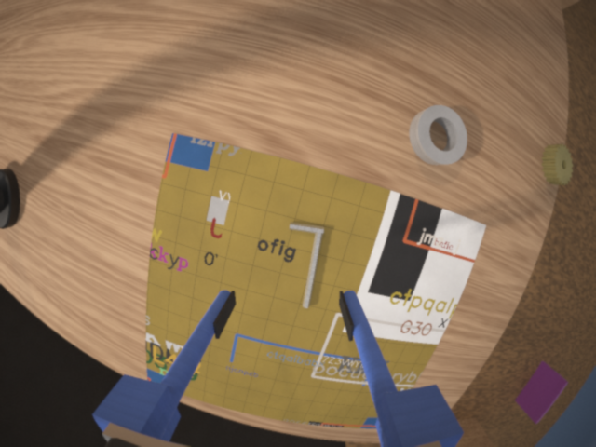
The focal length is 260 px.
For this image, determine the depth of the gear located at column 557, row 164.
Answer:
20.6 cm
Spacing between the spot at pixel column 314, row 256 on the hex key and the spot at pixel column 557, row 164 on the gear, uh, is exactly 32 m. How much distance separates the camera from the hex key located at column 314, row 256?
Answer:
23.5 cm
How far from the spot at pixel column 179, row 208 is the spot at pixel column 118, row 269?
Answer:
10.9 cm
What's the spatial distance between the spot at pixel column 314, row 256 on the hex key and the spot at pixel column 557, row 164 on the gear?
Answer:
Roughly 32.3 cm. The 32 m figure must have the wrong number or unit.
